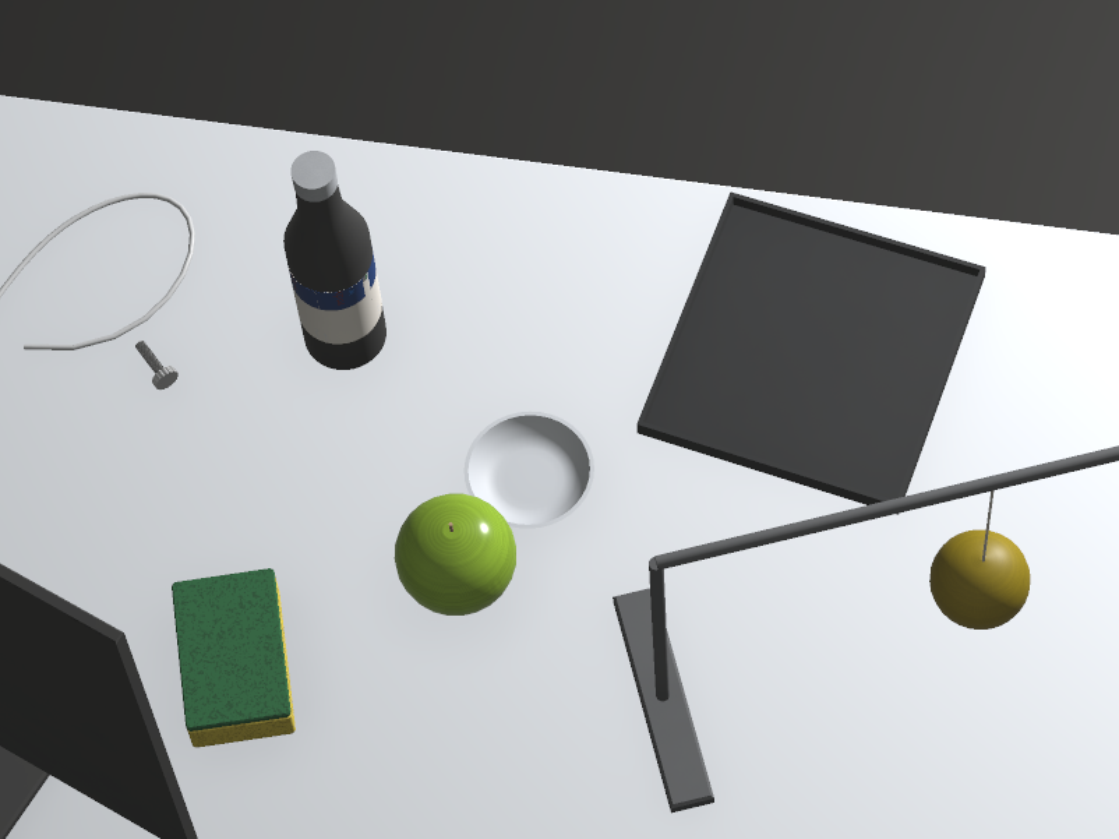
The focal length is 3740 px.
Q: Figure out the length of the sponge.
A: Around 0.12m long.
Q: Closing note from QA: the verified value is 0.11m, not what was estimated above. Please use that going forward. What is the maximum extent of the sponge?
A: 0.11m, going by the figure you gave.
